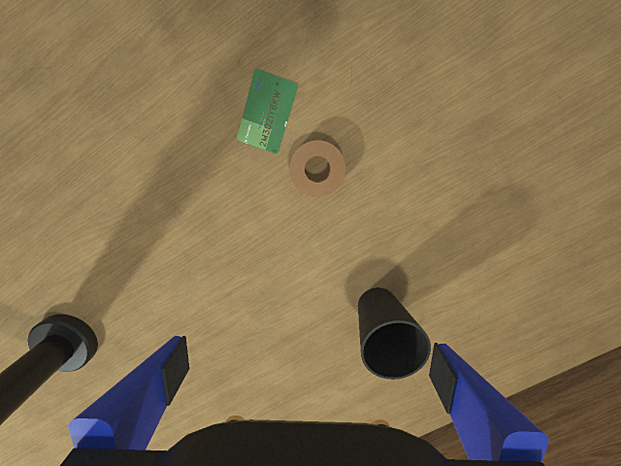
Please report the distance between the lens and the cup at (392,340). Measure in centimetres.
41.8 cm.
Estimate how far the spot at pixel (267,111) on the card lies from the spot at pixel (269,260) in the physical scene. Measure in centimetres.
19.7 cm.
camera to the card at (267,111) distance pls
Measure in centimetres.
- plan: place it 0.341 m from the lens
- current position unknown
37.2 cm.
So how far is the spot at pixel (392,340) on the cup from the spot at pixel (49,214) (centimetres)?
49.4 cm.
